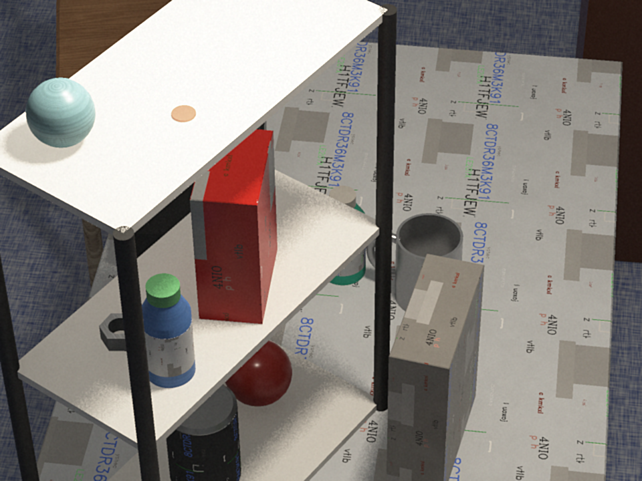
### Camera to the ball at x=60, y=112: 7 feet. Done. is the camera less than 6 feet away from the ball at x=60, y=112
No

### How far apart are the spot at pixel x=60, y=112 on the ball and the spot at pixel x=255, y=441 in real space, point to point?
3 feet

